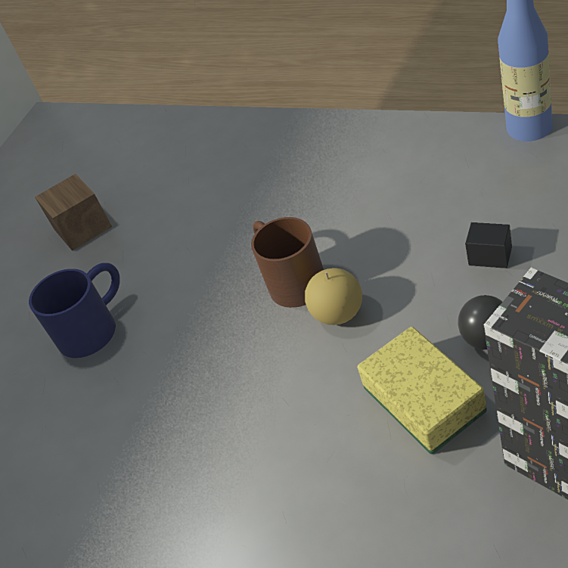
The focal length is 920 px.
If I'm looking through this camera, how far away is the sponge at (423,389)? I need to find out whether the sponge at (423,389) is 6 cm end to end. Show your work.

Actual size ≈ 11.8 cm
Edge pixels: (382, 347), (464, 428)
Size in the image = √((464 − 382)² + (428 − 347)²) = 115 px
Distance = focal length × actual size / size in the image = 920 × 11.8 / 115 = 94.4 cm
